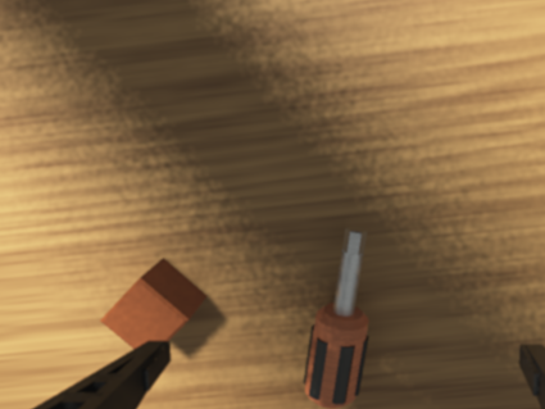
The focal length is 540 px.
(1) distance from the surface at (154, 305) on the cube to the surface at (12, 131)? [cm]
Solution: 10 cm
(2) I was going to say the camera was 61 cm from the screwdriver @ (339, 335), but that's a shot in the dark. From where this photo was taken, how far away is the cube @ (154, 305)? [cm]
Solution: 23.6 cm
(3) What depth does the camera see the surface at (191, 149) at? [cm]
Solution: 24.5 cm
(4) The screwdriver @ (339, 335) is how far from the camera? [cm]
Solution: 22.7 cm
